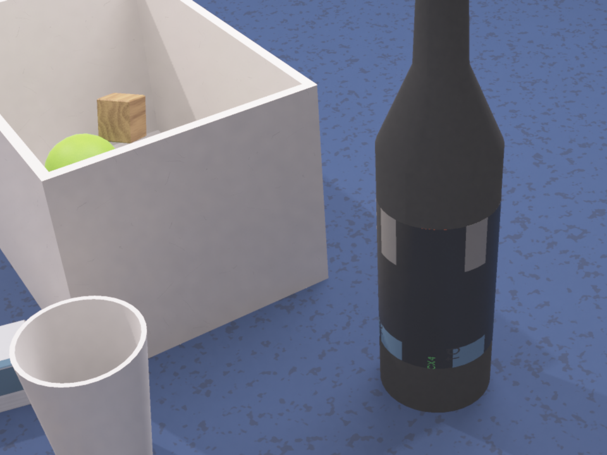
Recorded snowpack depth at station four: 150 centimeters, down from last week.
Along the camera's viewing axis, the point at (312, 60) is 111.6 centimeters out.
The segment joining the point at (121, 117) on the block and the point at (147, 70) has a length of 15.7 centimeters.
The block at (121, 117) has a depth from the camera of 82.3 centimeters.
